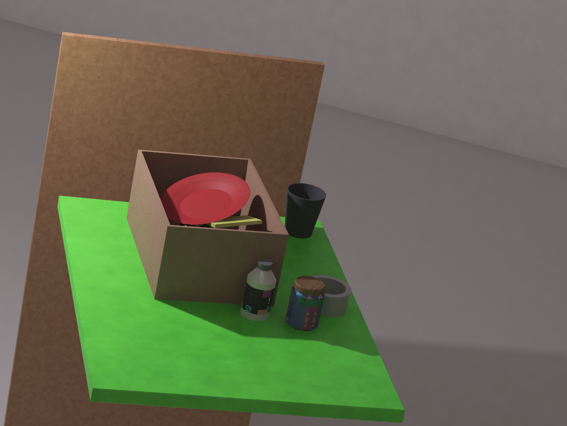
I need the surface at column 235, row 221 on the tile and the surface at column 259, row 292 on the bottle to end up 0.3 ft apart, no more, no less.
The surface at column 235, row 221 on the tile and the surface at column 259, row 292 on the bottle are 0.6 ft apart.
